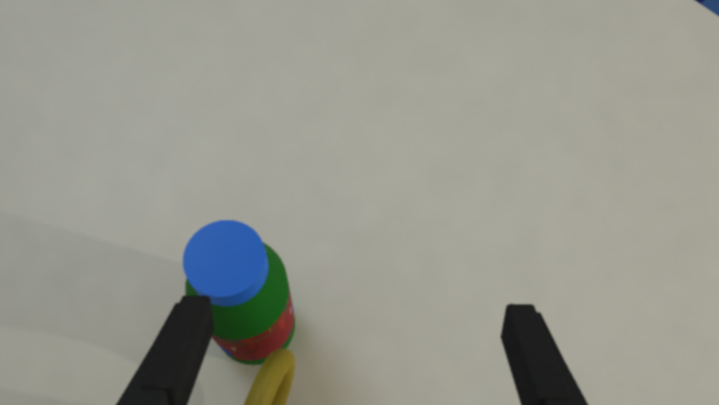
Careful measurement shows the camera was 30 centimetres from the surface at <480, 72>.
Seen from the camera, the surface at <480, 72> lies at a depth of 30 centimetres.
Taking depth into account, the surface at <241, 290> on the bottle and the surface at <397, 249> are 11 centimetres apart.
